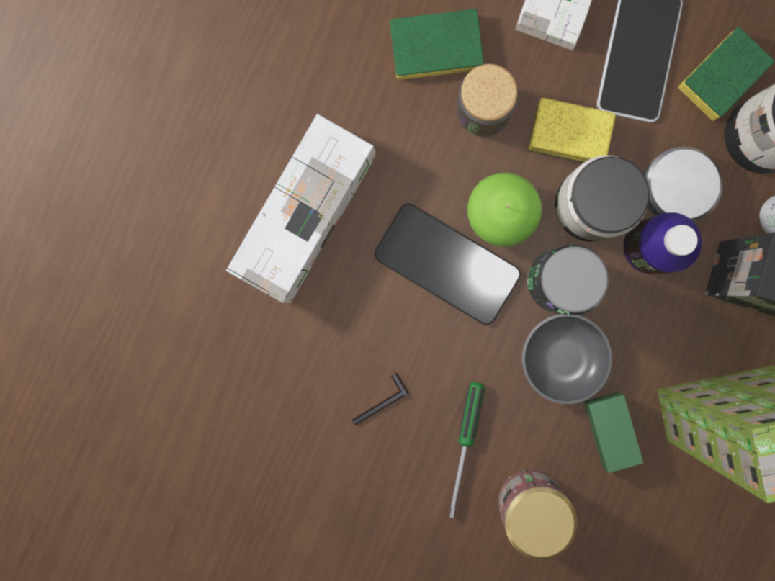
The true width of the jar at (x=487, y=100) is 60 millimeters.
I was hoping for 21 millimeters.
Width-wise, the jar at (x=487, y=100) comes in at 60 millimeters.
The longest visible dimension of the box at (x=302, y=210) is 194 millimeters.
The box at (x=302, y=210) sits 1044 millimeters from the camera.
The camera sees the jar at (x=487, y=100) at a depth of 1010 millimeters.
